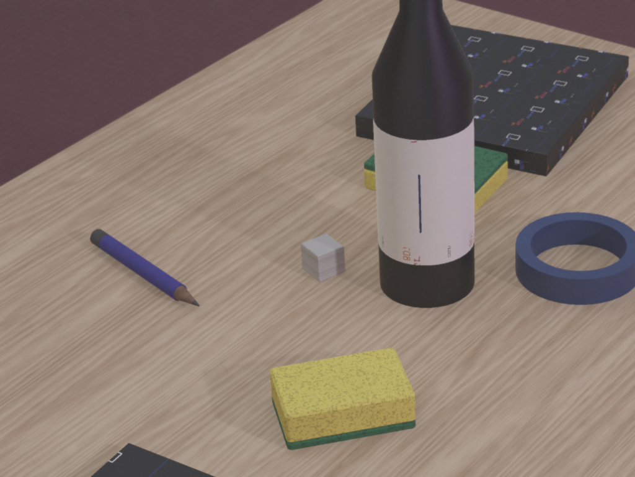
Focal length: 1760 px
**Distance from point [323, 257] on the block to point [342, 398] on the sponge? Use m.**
0.2 meters.

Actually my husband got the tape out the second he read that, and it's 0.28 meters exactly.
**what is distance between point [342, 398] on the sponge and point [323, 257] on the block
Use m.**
0.28 meters.

